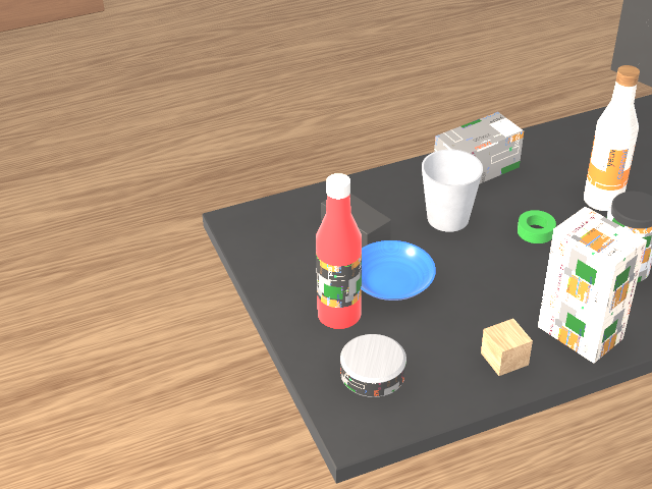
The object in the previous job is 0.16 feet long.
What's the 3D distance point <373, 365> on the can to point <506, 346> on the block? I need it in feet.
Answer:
About 0.6 feet.
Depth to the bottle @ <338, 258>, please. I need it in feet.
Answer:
About 4.5 feet.
